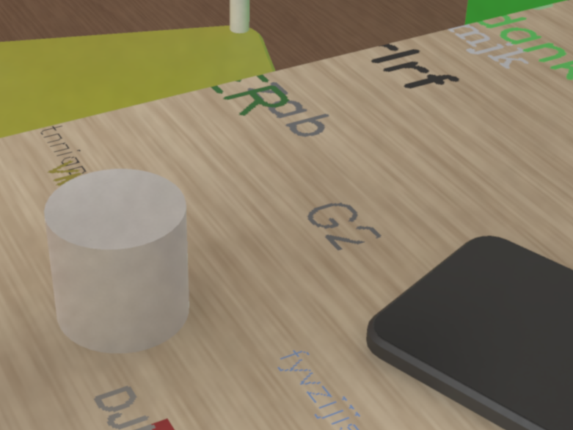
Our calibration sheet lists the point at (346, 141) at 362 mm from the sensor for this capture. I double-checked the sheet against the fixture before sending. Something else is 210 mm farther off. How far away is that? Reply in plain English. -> That would be 572 mm.
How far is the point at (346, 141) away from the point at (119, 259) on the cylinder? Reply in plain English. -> The vector from the point at (119, 259) on the cylinder to the point at (346, 141) has a length of 123 mm.
